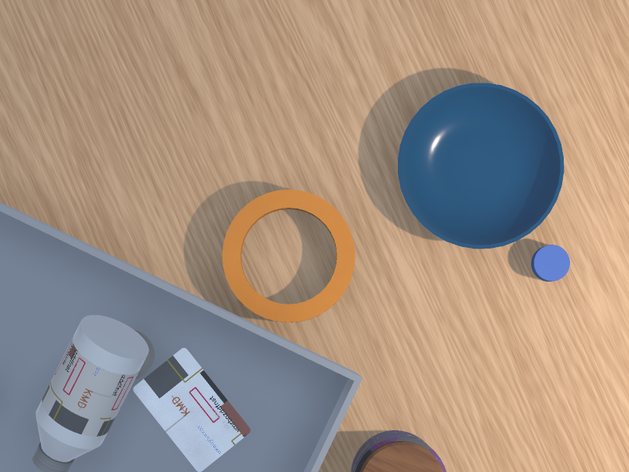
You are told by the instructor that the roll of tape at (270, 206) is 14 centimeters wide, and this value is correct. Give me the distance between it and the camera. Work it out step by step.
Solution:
Physical span = 14.0 cm (from the question)
Endpoints: (222, 256), (354, 256)
Span in pixels = 354 - 222 = 132 px
Focal length: about 2400 px
Distance from the camera = focal length * physical span / span in pixels = 2400 * 14.0 / 132 = 254.5 cm
